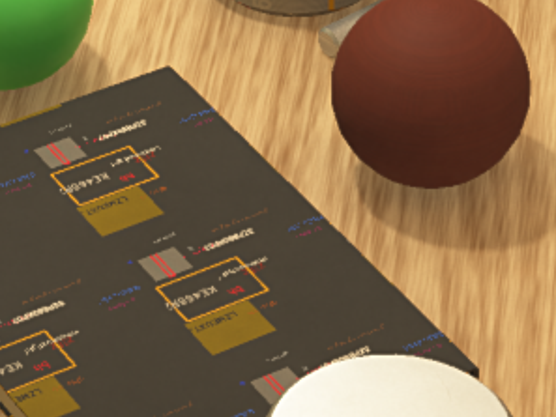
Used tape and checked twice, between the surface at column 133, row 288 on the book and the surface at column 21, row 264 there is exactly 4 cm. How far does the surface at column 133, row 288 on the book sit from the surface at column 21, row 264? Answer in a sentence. Taking depth into account, the surface at column 133, row 288 on the book and the surface at column 21, row 264 are 4 cm apart.
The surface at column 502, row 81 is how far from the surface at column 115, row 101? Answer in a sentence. The surface at column 115, row 101 and the surface at column 502, row 81 are 14.6 cm apart.
